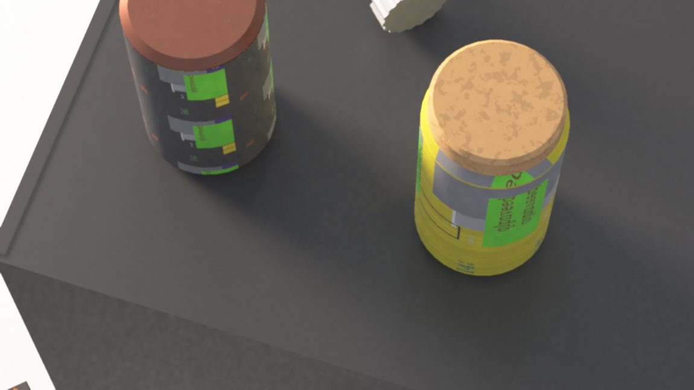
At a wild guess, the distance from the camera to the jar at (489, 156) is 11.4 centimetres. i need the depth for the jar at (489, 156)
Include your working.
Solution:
Physical size ≈ 6.4 cm
Edges: (418, 153), (562, 162)
Size in pixels = √((562 − 418)² + (162 − 153)²) = 144 px
Focal length ≈ 1920 px
Depth = focal length × physical size ÷ size in pixels = 1920 × 6.4 ÷ 144 = 85.3 cm
